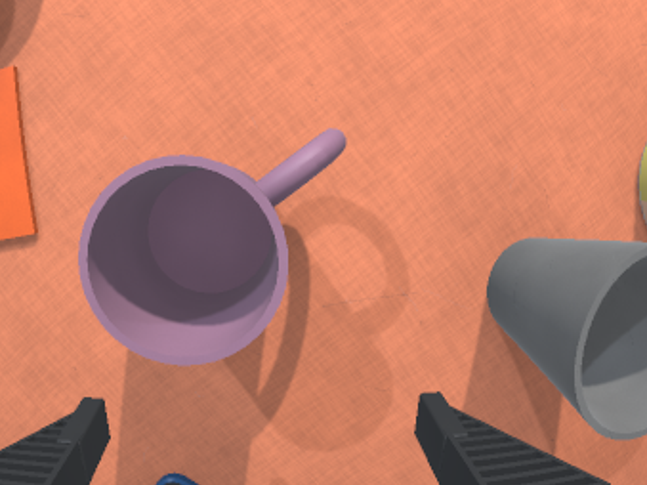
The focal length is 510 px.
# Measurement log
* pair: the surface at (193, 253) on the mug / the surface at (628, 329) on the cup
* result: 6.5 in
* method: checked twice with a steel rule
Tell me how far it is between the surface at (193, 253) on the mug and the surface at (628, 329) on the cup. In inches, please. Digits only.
6.5
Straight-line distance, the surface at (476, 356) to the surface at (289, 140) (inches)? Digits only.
4.6
